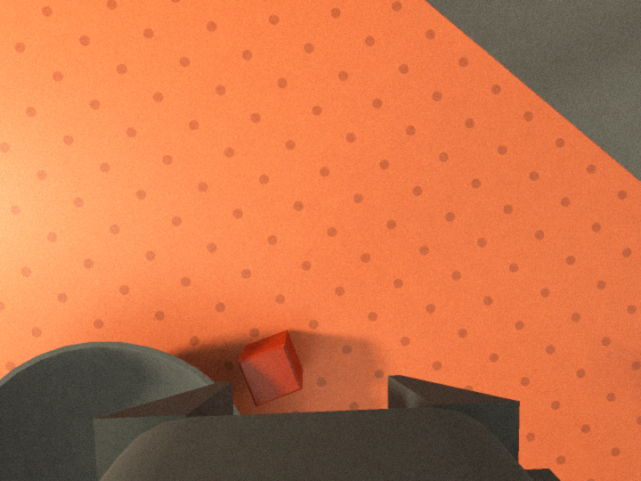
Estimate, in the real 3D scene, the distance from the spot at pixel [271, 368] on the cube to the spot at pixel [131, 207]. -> Around 13.8 cm.
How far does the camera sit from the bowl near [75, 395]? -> About 22.1 cm.
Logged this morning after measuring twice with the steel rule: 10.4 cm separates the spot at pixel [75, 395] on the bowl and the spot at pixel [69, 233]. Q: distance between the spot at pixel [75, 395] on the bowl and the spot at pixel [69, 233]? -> Using the given value, 10.4 cm.
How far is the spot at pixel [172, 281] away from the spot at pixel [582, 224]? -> 28.2 cm
